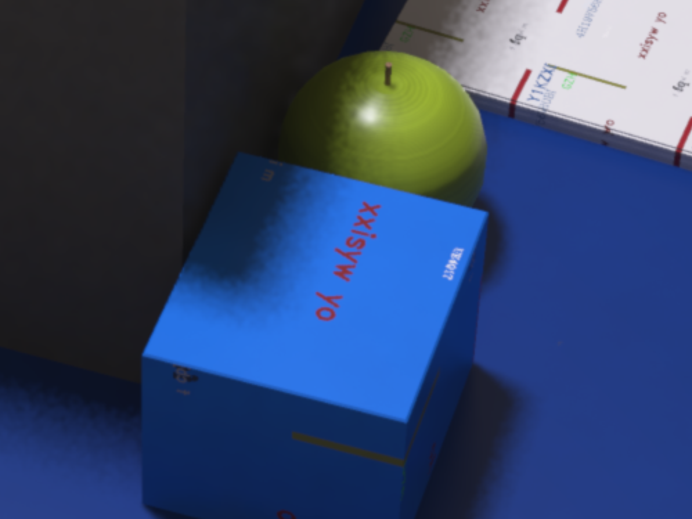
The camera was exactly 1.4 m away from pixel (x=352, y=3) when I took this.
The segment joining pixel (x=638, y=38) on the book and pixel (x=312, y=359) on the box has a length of 0.28 m.
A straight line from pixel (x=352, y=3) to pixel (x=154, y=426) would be 0.26 m long.
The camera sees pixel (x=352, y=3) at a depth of 1.4 m.
